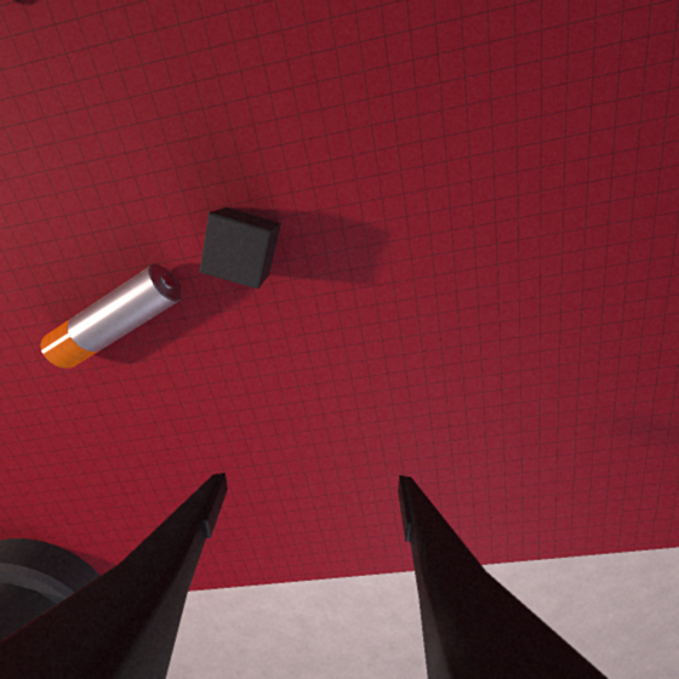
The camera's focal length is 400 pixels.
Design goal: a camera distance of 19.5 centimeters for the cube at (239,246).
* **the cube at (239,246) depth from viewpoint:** 14.9 centimeters
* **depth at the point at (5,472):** 22.9 centimeters
